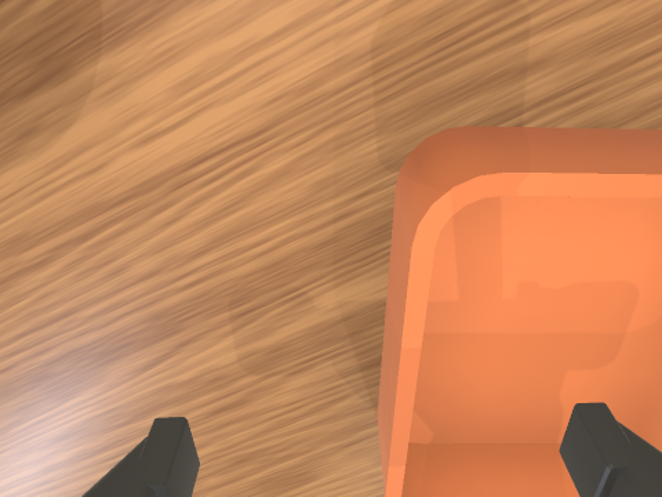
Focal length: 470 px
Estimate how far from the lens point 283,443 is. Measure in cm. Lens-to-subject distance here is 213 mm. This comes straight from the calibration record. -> 21.3 centimeters
